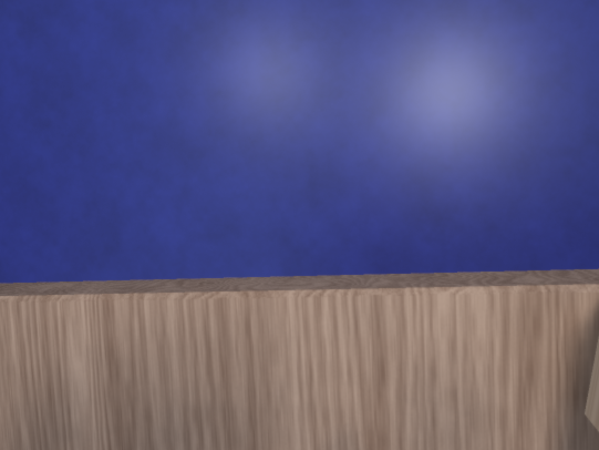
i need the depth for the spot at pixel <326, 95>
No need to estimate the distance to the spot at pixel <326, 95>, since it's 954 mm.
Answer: 954 mm
